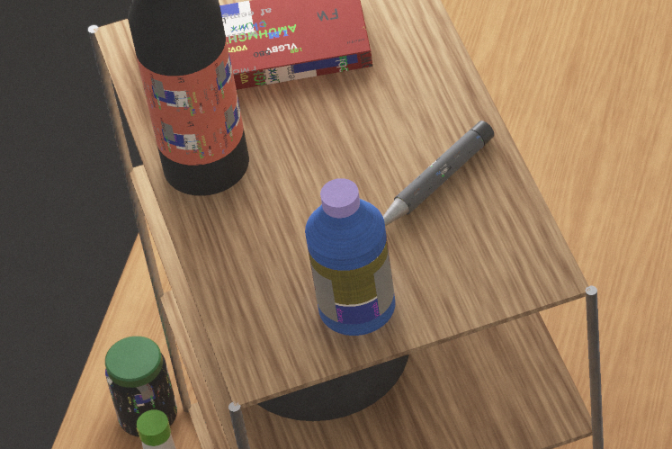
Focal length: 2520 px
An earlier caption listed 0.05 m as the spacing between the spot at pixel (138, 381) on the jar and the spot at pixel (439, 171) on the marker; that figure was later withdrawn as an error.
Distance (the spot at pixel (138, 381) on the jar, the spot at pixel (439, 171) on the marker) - 0.65 m
